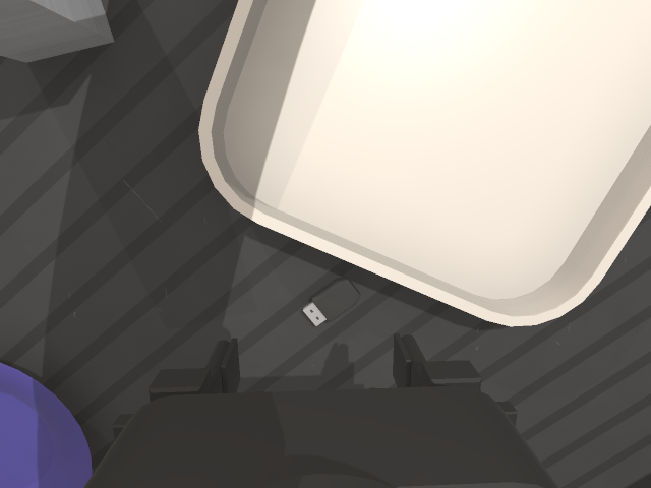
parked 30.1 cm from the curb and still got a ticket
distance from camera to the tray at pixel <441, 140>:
22 cm
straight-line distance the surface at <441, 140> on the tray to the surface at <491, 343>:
13.8 cm
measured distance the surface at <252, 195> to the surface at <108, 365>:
15.2 cm
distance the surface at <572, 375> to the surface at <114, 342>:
30.8 cm
